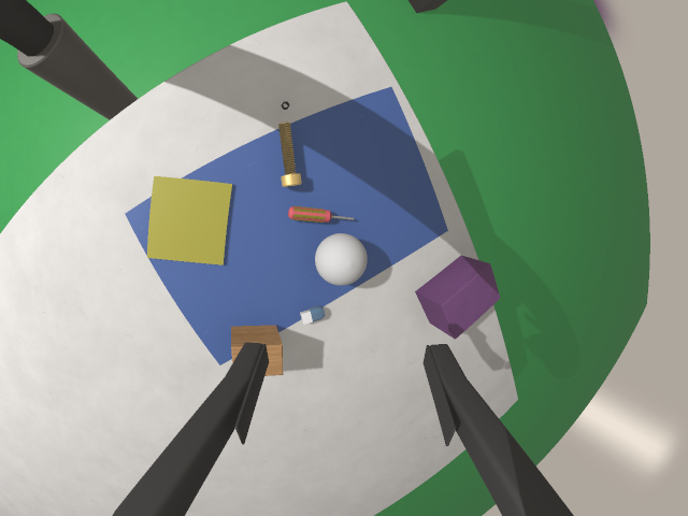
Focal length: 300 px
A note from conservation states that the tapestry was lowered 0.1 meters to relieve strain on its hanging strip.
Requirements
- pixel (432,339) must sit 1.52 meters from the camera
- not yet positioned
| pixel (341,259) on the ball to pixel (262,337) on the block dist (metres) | 0.14 |
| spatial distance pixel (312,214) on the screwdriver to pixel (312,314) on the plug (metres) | 0.14 |
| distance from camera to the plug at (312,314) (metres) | 0.41 |
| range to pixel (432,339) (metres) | 0.51 |
